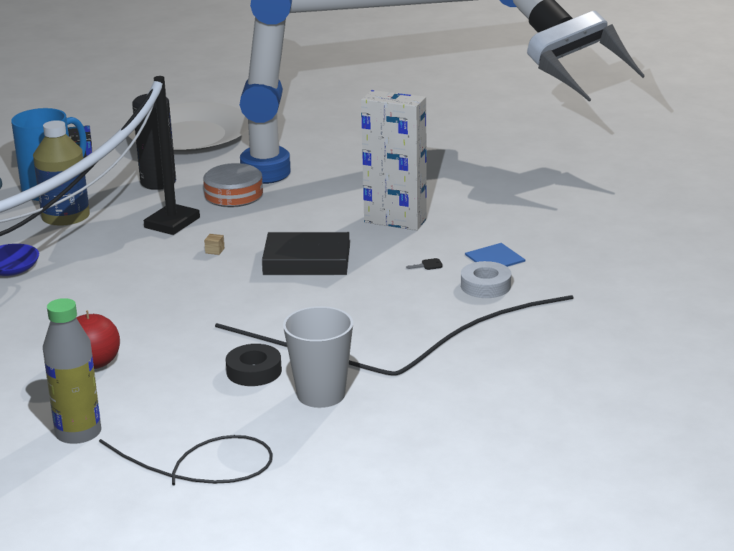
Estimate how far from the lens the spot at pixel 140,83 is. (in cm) 261
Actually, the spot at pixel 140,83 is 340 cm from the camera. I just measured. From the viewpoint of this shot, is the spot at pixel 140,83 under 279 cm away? no
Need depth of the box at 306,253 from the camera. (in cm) 257
